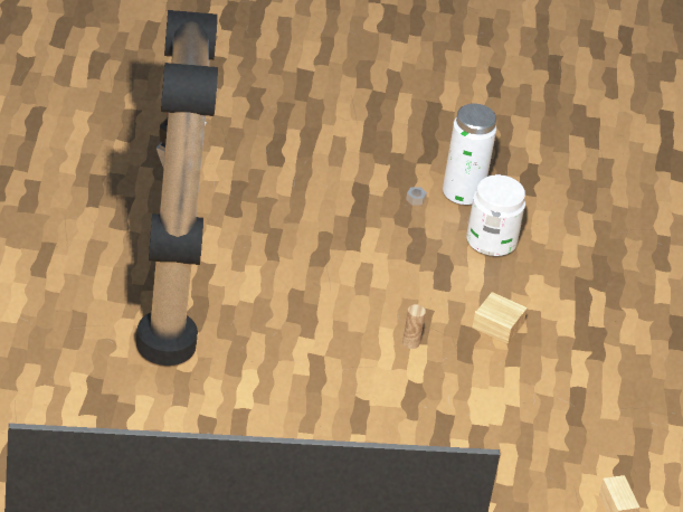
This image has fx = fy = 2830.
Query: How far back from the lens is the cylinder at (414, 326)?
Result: 3.94 m
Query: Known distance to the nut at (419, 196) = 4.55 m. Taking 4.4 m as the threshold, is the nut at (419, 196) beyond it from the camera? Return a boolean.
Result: true
